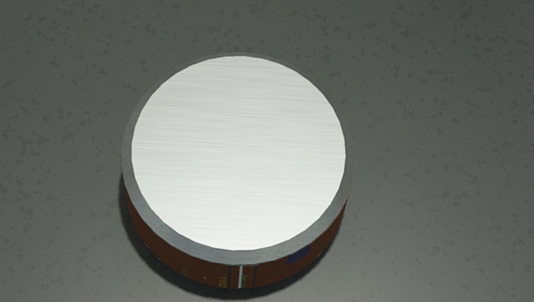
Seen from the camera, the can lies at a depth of 41.3 centimeters.
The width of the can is 8.4 centimeters.
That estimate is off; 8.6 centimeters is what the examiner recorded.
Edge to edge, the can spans 8.6 centimeters.
